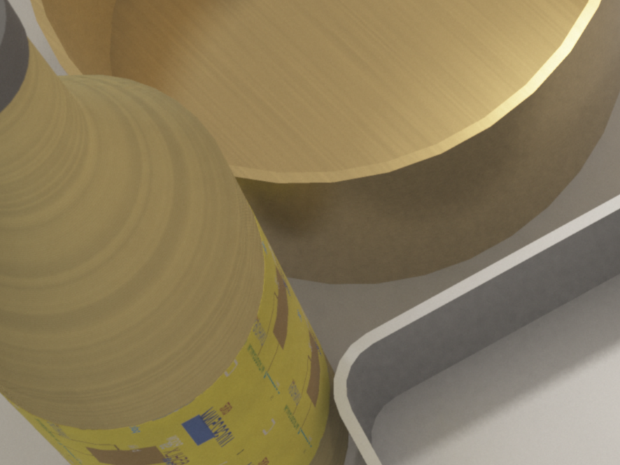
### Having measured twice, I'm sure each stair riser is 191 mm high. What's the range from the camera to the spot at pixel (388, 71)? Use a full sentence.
The range from the camera to the spot at pixel (388, 71) is 775 mm.

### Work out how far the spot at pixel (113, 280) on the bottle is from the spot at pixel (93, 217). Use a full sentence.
A straight line from the spot at pixel (113, 280) on the bottle to the spot at pixel (93, 217) would be 18 mm long.

